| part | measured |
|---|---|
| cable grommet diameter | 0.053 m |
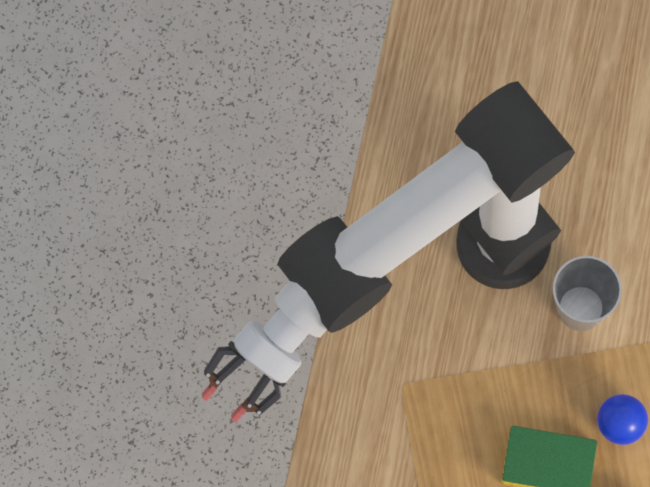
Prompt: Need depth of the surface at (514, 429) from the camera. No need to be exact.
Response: 3.4 m

